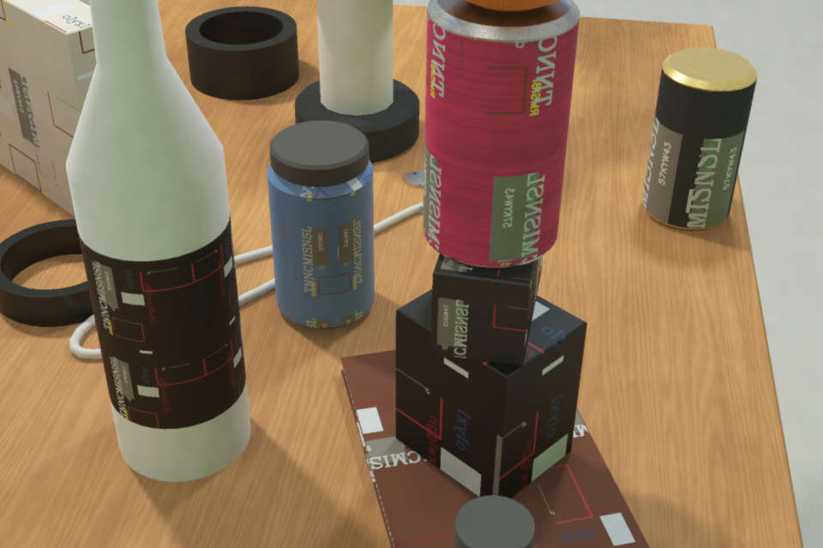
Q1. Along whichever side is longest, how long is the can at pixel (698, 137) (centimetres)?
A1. 13.3 cm

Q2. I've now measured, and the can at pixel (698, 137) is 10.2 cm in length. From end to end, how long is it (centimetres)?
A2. 10.2 cm

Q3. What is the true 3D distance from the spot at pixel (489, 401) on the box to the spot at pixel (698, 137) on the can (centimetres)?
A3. 24.9 cm

